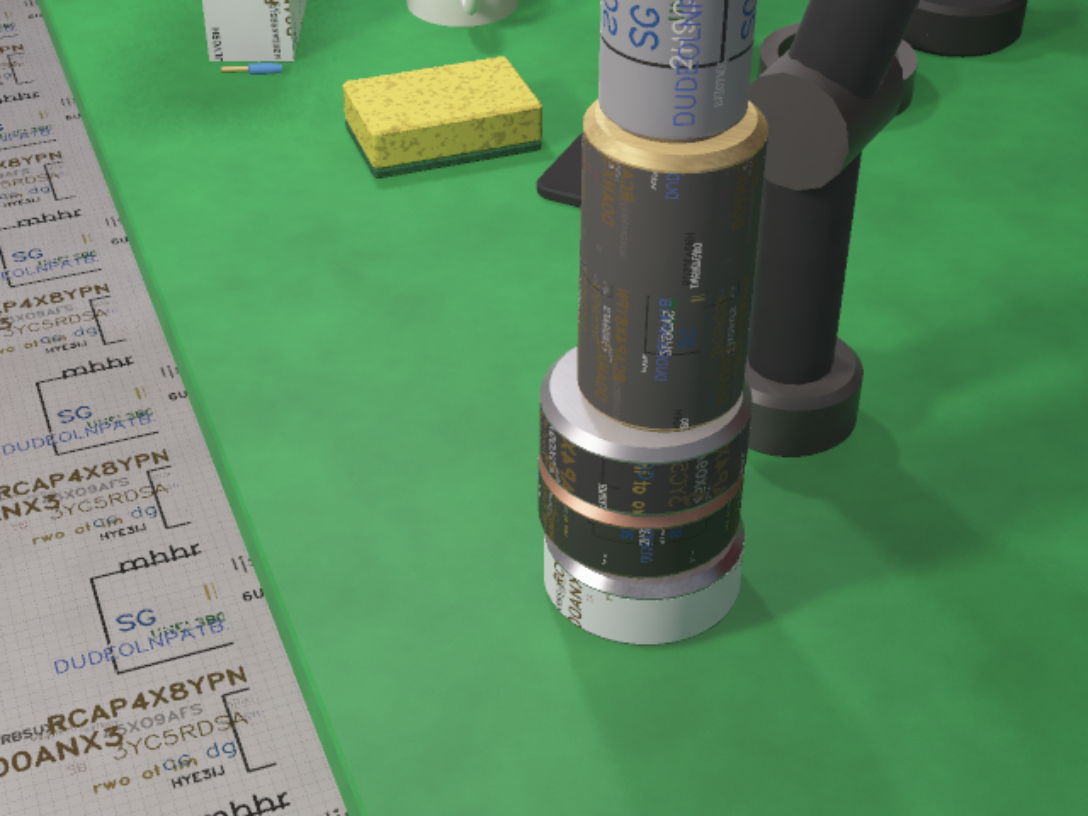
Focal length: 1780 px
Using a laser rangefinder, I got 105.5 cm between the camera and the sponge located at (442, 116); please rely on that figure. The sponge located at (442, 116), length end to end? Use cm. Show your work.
Depth: about 105.5 cm (as stated)
Opposite edges: (348, 132), (538, 101)
Size in the image = sqrt((538 - 348)^2 + (132 - 101)^2) = 193 px
Actual size = depth * size in the image / focal length = 105.5 * 193 / 1780 = 11.4 cm
